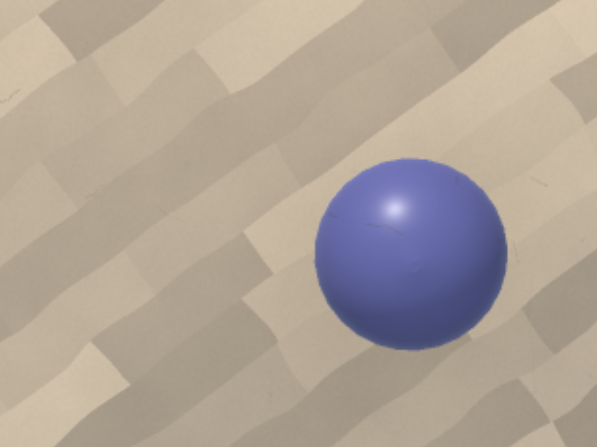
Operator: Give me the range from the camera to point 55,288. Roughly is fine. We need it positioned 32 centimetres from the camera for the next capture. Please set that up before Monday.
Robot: About 24 centimetres.
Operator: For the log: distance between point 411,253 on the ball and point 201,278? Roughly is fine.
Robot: About 7 centimetres.
